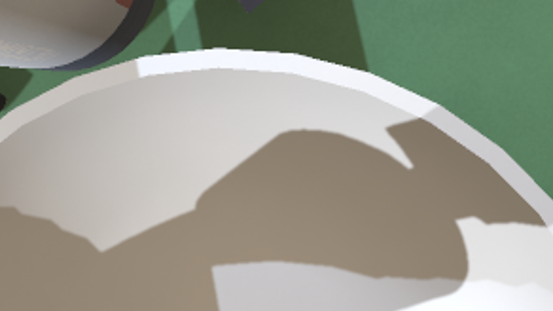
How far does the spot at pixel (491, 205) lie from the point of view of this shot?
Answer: 103 millimeters
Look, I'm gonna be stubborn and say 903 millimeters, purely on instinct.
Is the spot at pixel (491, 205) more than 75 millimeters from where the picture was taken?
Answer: yes
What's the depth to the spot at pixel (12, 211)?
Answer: 111 millimeters
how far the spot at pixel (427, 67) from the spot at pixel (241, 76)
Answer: 49 millimeters
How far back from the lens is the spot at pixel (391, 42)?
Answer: 127 millimeters
